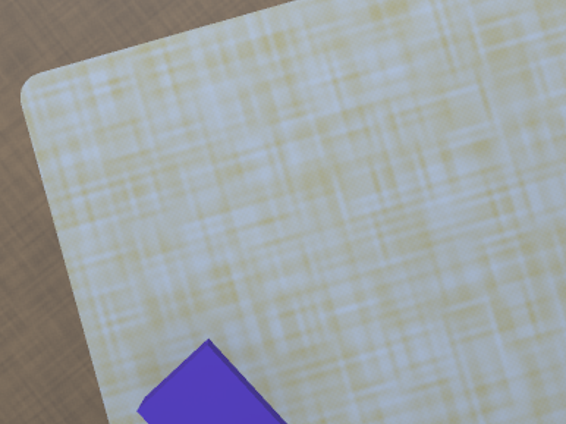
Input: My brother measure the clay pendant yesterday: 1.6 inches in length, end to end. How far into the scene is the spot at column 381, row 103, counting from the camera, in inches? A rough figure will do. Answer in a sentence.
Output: The range from the camera to the spot at column 381, row 103 is 11 inches.
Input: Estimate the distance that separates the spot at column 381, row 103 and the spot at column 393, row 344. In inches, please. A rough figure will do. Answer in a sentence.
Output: Measured in 3D, the distance from the spot at column 381, row 103 to the spot at column 393, row 344 is 4 inches.
